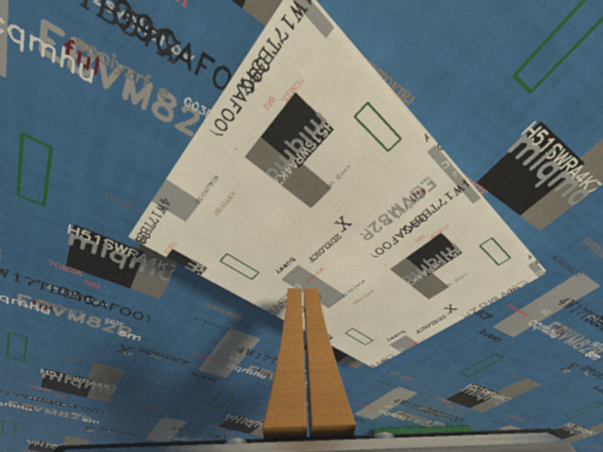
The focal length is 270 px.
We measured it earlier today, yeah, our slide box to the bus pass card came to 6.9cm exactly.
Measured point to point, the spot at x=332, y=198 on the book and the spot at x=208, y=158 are 5.2cm apart.
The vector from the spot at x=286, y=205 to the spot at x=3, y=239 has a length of 15.4cm.
